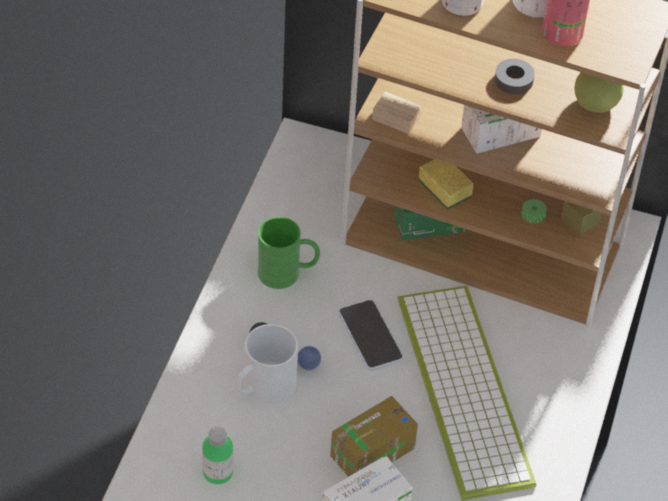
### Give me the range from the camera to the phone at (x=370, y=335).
3.46 metres

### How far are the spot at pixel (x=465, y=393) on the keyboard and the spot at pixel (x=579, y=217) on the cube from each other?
0.36 metres

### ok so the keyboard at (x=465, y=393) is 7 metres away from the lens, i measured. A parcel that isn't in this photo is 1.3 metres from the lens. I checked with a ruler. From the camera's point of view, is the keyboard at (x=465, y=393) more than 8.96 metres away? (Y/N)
N

